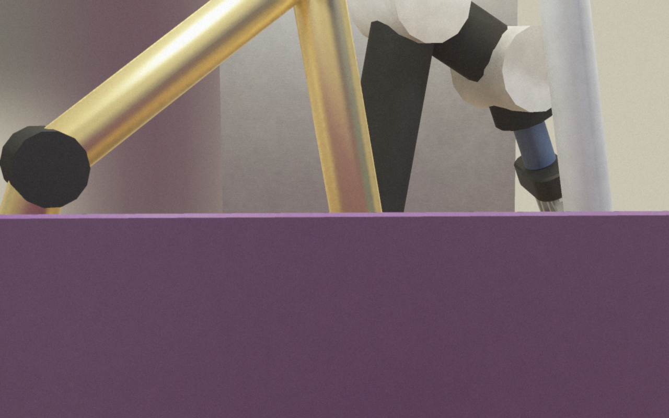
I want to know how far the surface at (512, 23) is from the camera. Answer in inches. Its depth is about 97.6 inches.
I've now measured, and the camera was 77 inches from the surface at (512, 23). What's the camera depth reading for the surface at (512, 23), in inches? Depth: 77 inches.
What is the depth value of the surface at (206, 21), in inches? The camera is 35.5 inches from the surface at (206, 21).
